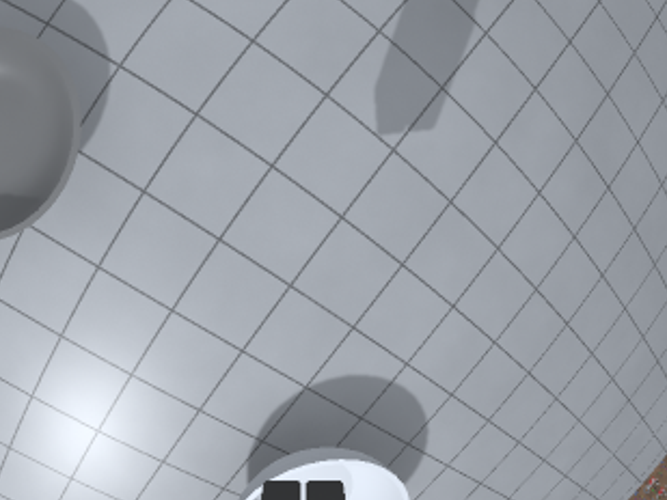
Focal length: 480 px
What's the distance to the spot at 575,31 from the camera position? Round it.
22 cm
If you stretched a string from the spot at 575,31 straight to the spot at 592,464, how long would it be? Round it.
31 cm
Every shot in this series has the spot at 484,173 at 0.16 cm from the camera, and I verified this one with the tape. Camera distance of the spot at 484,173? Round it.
I think there's been a mix-up: it looks like 22 cm, not 0.16 cm.
